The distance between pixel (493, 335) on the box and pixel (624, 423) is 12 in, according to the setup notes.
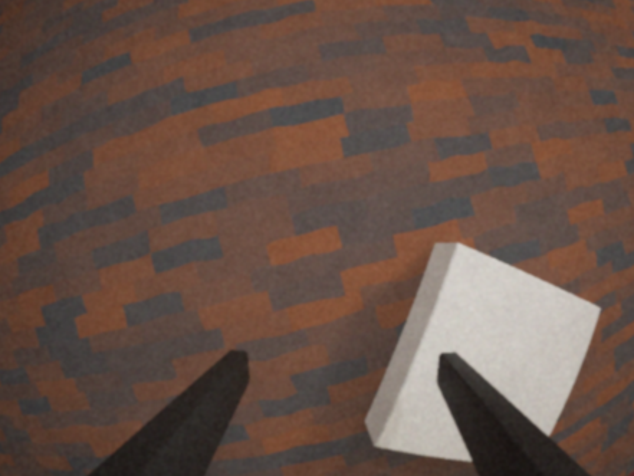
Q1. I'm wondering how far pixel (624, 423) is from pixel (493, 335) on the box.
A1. Using the given value, 12 in.

